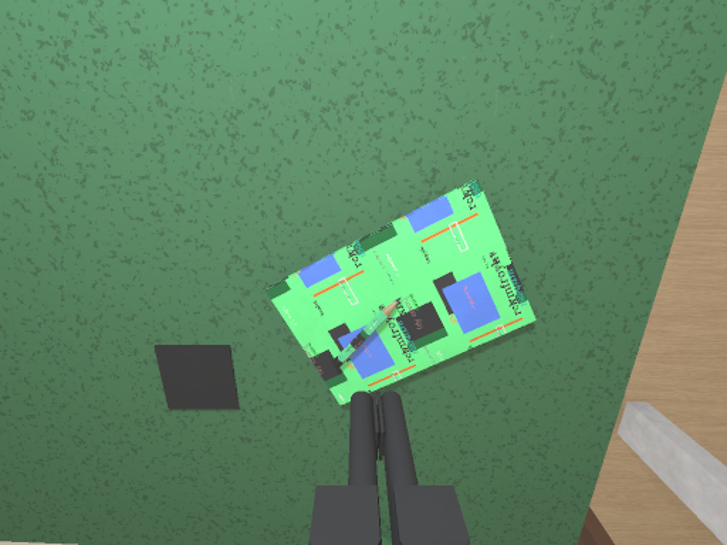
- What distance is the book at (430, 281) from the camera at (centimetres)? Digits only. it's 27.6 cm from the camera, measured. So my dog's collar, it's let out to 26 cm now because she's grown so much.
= 27.6
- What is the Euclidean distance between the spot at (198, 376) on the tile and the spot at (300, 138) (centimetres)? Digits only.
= 25.1
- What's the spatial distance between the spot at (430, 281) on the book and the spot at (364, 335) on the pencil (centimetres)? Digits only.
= 7.6
